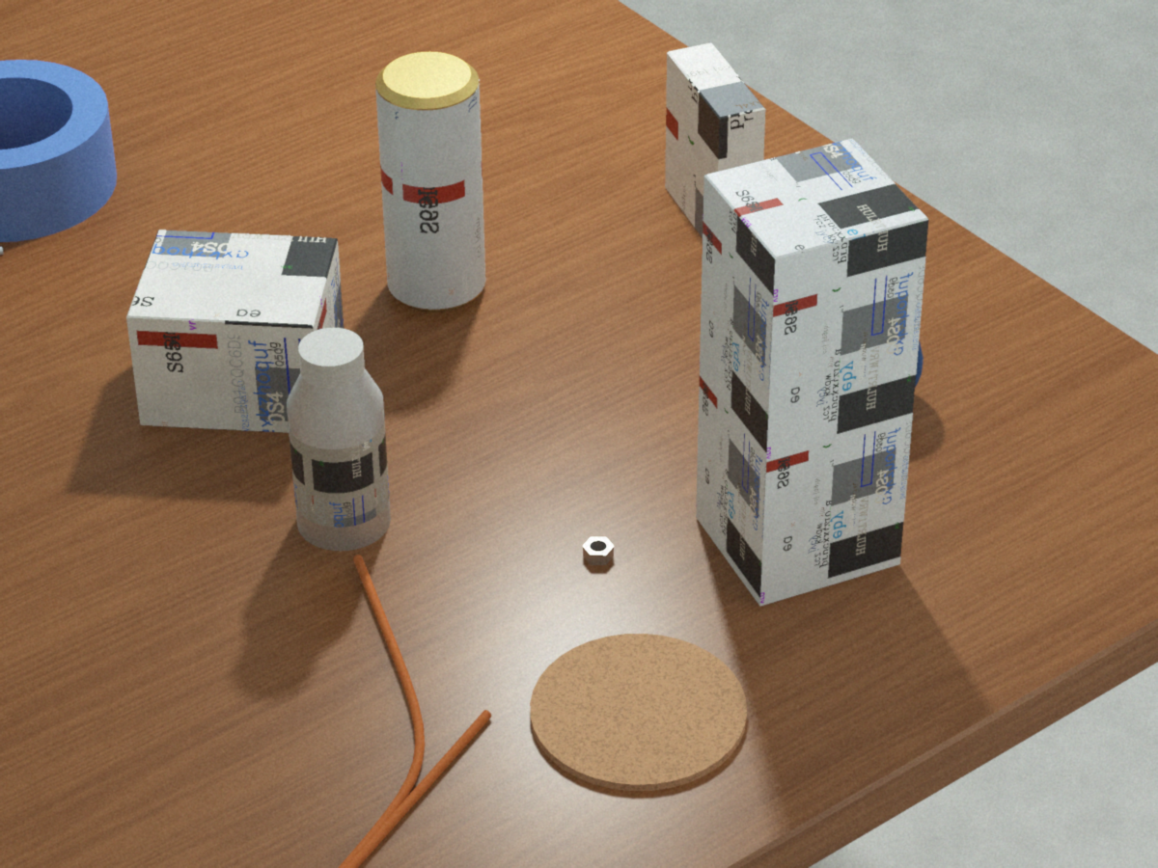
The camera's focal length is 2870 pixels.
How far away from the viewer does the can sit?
Roughly 1.48 m from the viewpoint.
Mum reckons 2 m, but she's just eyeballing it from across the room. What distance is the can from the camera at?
That's 1.48 m.
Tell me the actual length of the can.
0.14 m or so.
